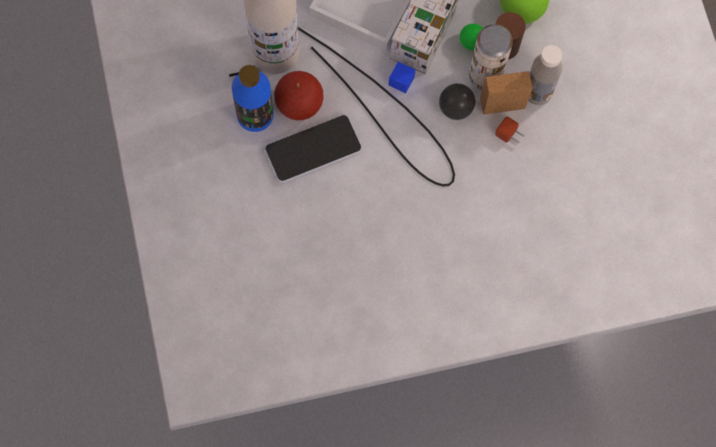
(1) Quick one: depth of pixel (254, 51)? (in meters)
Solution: 2.06 m
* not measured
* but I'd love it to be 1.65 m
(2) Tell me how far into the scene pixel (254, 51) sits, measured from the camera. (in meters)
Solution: 2.06 m
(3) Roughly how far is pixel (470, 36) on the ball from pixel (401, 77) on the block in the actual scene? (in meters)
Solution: 0.13 m
